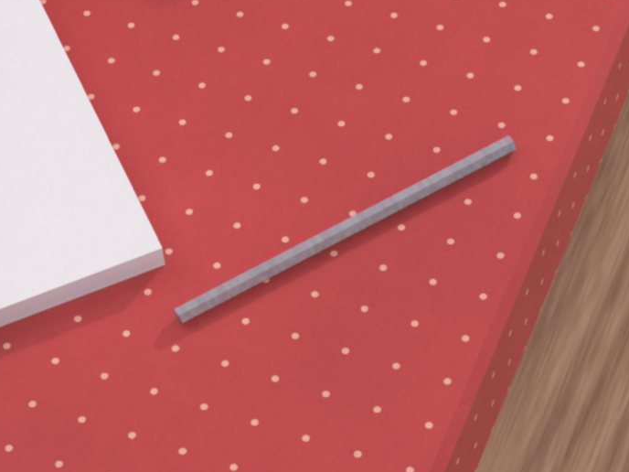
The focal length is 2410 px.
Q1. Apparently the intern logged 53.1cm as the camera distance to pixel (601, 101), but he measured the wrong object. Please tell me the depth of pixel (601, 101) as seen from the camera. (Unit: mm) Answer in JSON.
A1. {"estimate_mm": 462}

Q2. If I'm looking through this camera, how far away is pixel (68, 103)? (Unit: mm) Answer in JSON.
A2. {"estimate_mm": 454}

